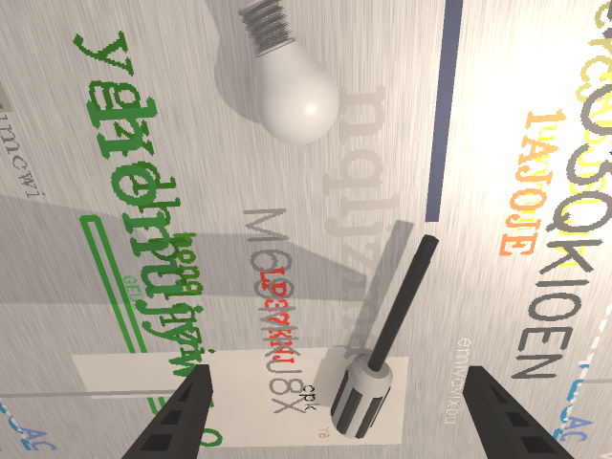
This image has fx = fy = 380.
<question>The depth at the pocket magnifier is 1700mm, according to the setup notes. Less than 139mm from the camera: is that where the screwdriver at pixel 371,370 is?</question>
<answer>No</answer>
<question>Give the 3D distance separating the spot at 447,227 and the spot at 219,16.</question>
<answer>Roughly 120mm</answer>
